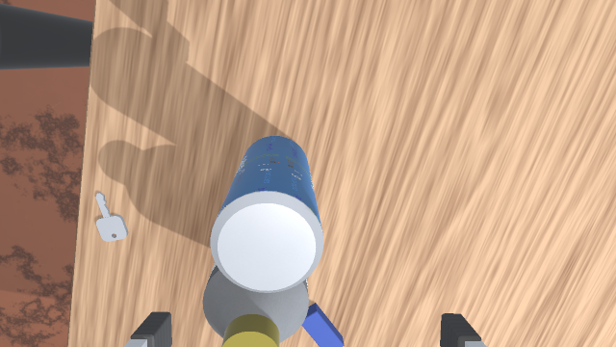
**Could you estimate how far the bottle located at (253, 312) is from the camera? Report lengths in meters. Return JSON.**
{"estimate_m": 0.196}

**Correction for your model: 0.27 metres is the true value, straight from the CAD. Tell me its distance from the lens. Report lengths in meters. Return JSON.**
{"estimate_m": 0.27}

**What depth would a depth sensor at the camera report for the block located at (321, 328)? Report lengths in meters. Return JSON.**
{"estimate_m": 0.452}

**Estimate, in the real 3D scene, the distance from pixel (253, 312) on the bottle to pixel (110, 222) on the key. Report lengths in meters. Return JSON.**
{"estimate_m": 0.234}

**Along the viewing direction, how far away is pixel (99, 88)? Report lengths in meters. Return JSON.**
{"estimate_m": 0.371}

